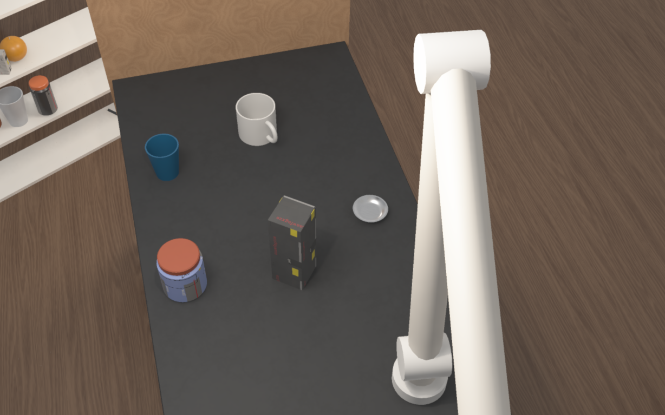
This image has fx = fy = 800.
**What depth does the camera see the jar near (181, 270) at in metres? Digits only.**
1.53

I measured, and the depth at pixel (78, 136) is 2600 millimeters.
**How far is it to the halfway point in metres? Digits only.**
1.3

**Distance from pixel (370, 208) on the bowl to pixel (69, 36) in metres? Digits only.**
1.19

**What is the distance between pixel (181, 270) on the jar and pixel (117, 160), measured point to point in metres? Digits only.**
1.24

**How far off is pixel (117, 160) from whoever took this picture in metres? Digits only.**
2.55

